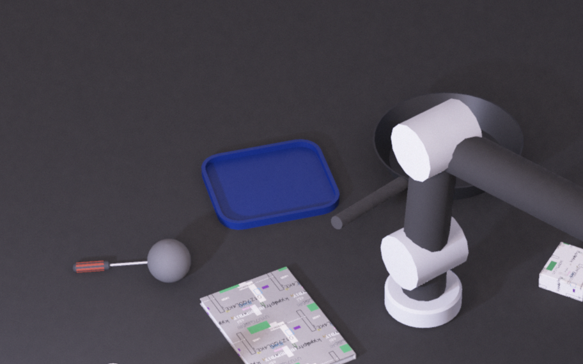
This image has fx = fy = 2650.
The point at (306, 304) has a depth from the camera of 3.97 m.
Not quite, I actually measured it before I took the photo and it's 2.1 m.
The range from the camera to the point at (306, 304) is 2.1 m.
